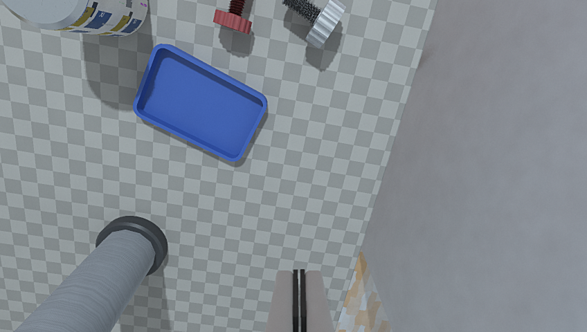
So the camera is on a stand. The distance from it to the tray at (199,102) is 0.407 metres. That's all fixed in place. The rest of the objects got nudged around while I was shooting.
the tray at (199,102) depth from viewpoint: 0.407 metres
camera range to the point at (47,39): 0.38 metres
